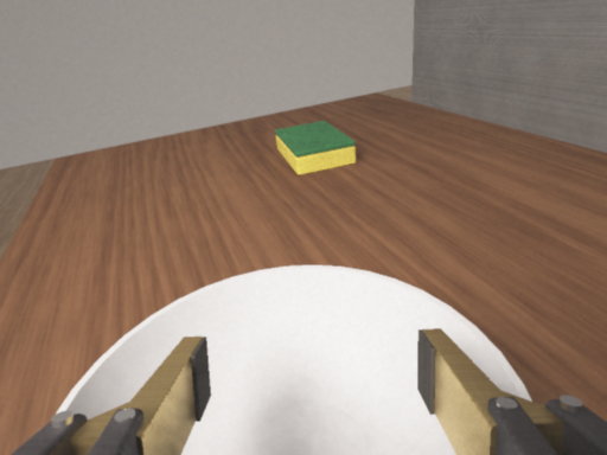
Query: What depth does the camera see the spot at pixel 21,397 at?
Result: around 8.5 in
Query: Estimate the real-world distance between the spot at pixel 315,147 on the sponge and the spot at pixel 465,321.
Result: around 12.5 in
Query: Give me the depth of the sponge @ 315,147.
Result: around 17.5 in
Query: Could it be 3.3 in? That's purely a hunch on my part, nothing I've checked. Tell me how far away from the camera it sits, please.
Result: around 17.5 in
